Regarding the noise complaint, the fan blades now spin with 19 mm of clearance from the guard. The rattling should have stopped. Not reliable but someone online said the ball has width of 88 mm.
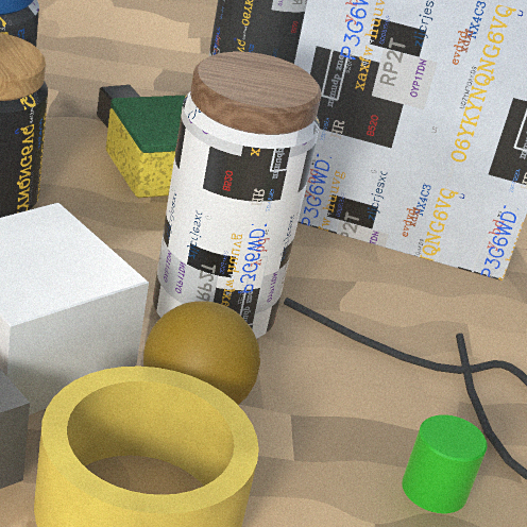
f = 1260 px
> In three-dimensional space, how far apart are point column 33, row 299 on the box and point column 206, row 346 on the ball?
Approximately 87 mm.
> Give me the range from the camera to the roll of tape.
Approximately 533 mm.
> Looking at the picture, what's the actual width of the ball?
Approximately 56 mm.
